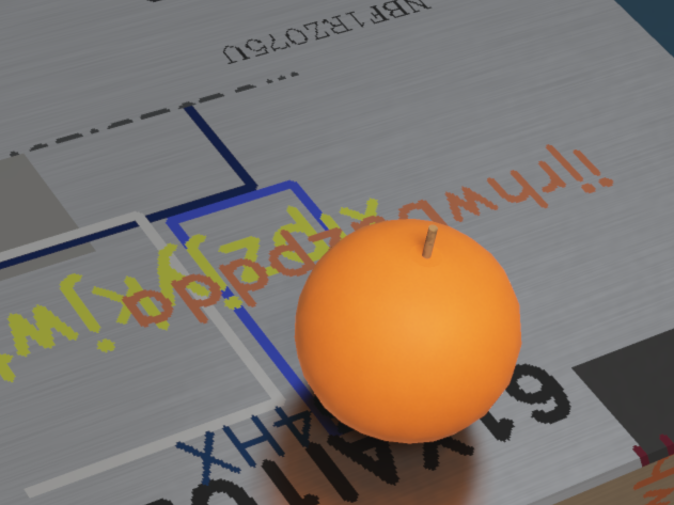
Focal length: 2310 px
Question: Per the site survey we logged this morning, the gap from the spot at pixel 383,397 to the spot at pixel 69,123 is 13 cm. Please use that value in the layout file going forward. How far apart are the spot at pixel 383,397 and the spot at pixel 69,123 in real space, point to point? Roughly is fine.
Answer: 13 cm

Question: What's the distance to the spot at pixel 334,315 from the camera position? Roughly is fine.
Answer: 48 cm

